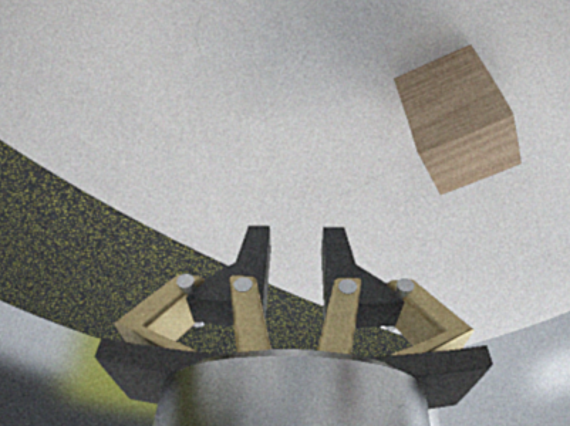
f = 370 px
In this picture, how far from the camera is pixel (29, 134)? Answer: around 6.2 inches
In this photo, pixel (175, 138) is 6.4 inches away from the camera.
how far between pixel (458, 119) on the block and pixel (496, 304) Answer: around 15.9 inches
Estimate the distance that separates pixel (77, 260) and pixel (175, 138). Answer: around 87.1 inches
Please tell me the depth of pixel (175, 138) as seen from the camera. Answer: 6.4 inches
